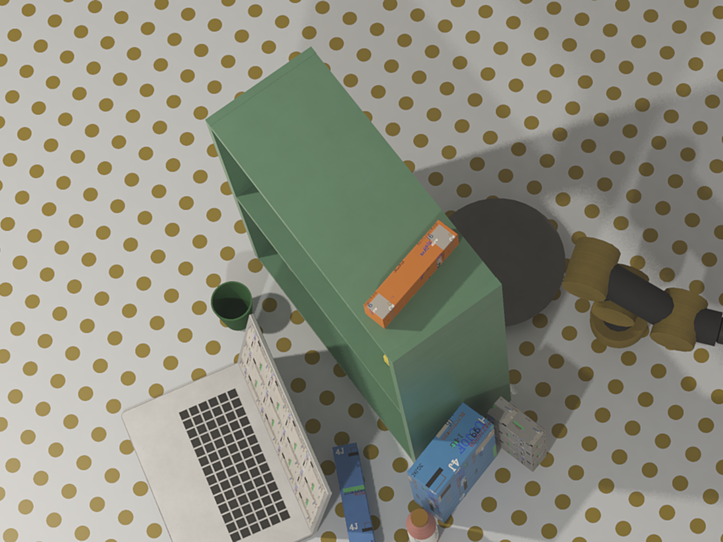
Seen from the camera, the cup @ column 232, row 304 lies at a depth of 4.3 m.
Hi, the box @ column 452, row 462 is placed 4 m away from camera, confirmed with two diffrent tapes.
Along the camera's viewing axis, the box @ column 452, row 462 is 4 m out.
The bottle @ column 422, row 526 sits 4 m from the camera.
